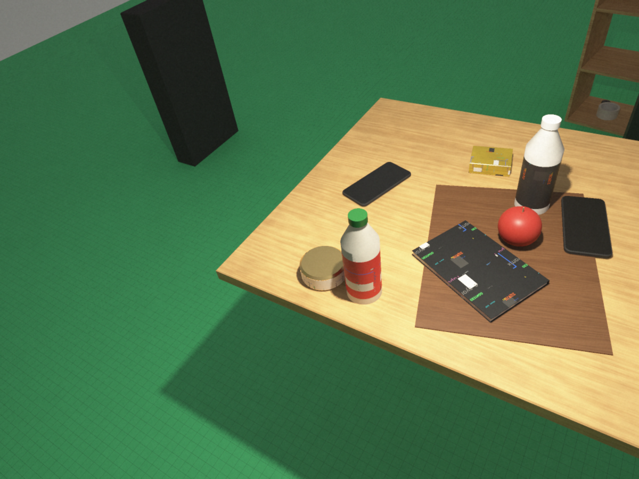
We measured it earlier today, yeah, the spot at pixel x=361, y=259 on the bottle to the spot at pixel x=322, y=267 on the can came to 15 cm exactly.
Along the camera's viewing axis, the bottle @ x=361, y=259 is 92.2 cm out.
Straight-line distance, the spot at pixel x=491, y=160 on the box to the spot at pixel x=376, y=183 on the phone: 30.8 cm.
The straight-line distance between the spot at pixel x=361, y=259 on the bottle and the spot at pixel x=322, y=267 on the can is 15 cm.
